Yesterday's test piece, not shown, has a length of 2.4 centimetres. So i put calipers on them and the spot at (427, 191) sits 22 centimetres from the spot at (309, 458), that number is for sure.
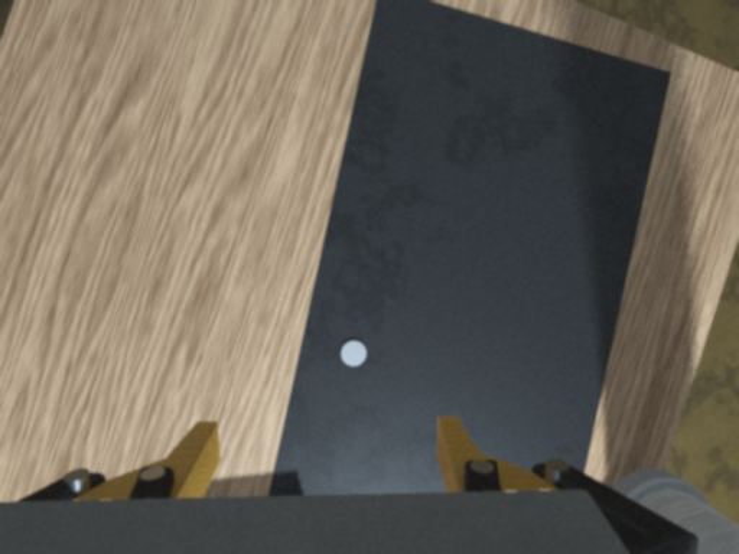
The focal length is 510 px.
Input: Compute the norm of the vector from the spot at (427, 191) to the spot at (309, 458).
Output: 22 centimetres.
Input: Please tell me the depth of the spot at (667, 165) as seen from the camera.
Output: Approx. 41.7 centimetres.
